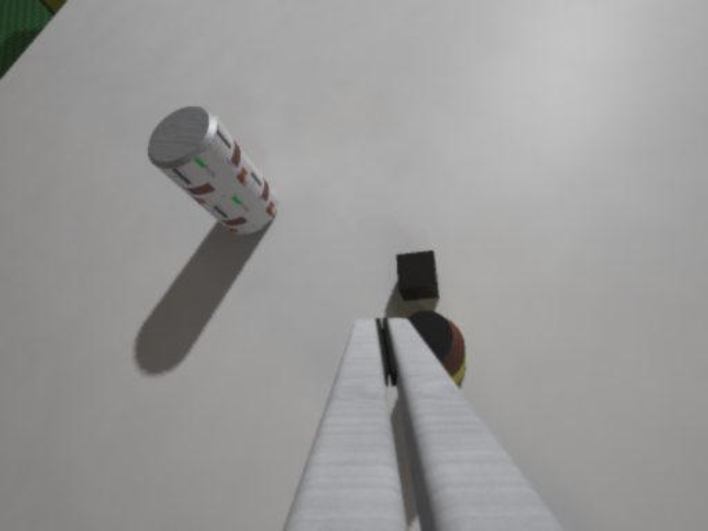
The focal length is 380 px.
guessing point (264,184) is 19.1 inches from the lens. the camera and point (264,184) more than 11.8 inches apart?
Yes.

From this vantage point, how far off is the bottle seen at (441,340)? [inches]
8.5

